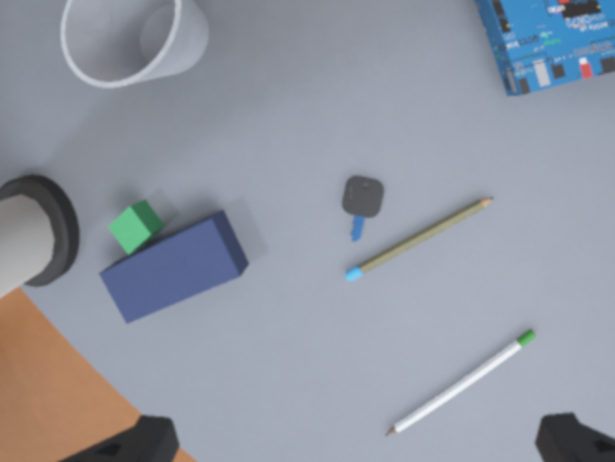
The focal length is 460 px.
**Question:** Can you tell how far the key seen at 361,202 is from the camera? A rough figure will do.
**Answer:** 0.3 m

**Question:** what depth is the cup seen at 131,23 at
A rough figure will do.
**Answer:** 0.27 m

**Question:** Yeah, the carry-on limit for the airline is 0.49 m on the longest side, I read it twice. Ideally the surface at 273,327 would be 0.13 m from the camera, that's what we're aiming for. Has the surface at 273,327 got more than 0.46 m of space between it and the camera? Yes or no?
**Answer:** no

